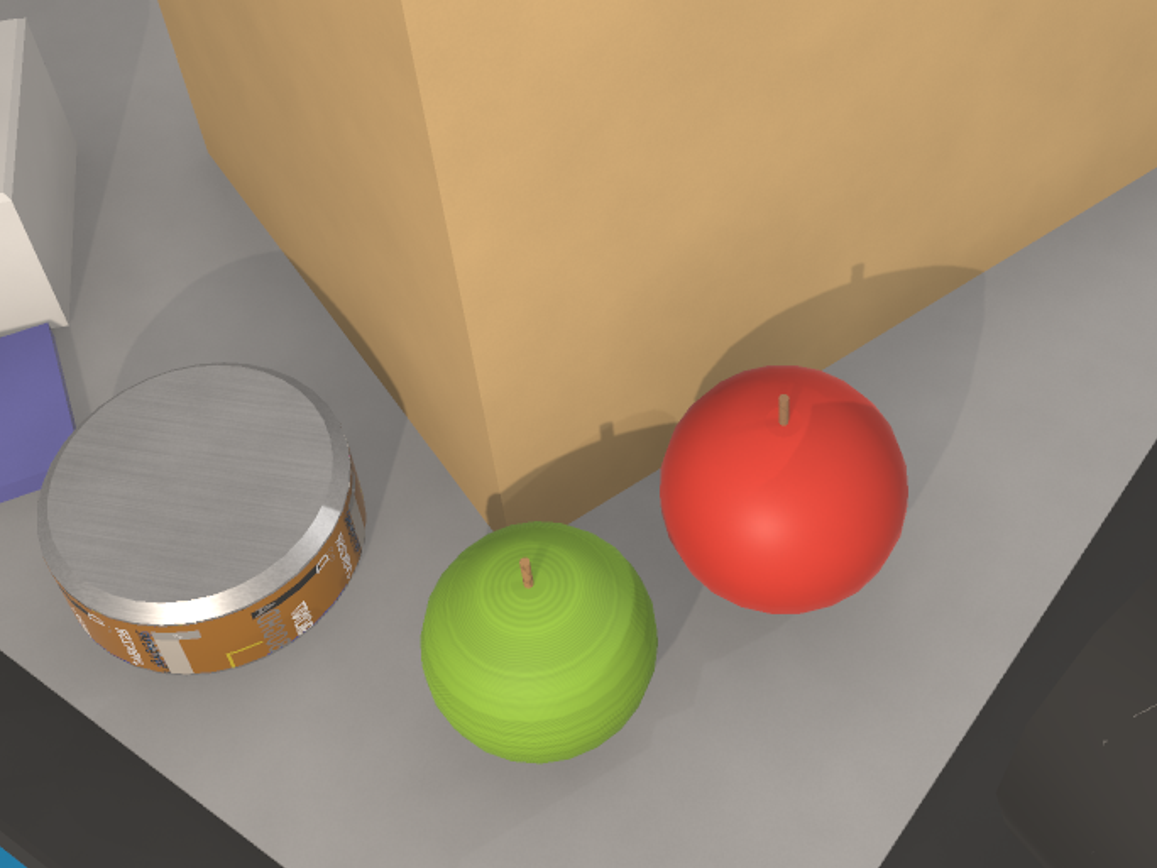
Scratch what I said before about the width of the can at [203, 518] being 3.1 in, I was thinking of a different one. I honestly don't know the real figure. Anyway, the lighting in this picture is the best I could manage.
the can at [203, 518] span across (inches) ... 3.2
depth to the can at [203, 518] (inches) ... 19.3
